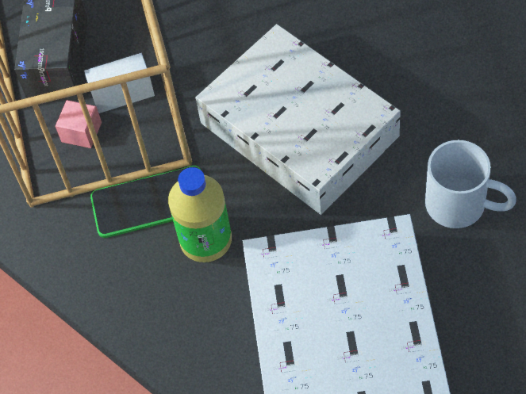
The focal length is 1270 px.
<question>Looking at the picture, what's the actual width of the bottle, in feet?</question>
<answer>0.2ft.</answer>
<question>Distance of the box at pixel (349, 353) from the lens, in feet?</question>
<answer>4.7ft.</answer>
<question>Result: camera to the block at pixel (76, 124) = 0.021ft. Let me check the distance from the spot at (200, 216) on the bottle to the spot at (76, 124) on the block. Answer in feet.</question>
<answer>0.8ft.</answer>
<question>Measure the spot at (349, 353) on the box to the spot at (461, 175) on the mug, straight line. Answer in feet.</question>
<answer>1ft.</answer>
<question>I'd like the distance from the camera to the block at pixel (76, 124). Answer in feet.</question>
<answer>0.021ft can't be right. It looks like about 5.3ft.</answer>
